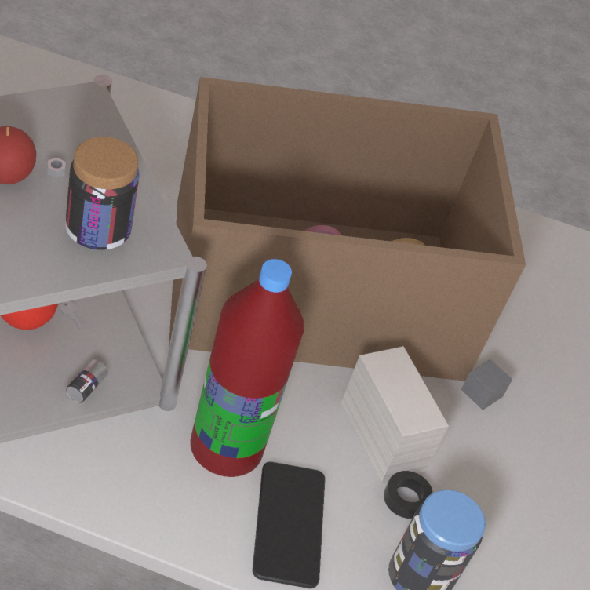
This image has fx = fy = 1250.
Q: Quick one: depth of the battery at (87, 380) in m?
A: 1.46 metres
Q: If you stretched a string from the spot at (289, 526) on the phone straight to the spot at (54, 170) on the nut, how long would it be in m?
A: 0.48 metres
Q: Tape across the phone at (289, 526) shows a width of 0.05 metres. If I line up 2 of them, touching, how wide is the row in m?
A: 0.1 metres
